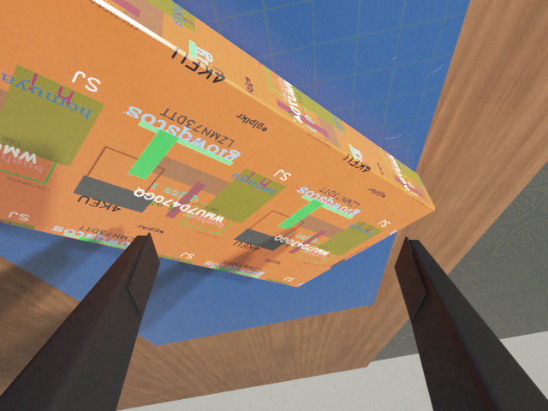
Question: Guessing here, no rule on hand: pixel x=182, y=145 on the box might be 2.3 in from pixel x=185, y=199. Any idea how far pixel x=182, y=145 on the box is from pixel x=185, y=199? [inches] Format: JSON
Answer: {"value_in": 1.3}

